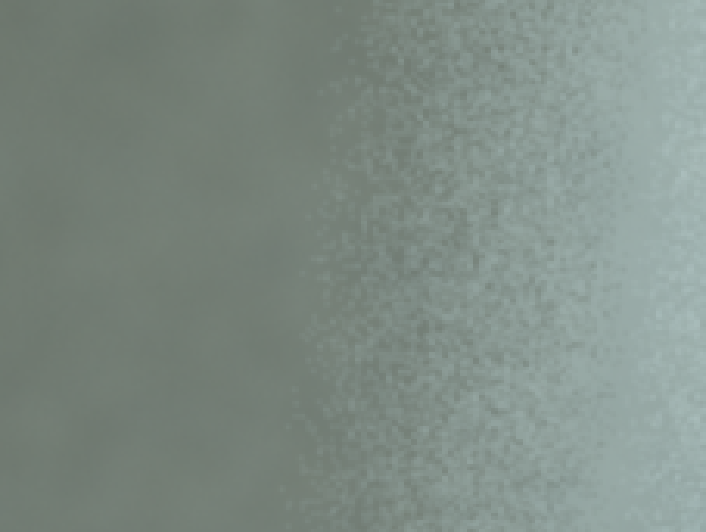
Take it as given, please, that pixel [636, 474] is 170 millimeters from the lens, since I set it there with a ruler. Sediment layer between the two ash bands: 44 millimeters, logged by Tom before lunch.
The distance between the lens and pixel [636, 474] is 170 millimeters.
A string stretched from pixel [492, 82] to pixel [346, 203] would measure 28 millimeters.
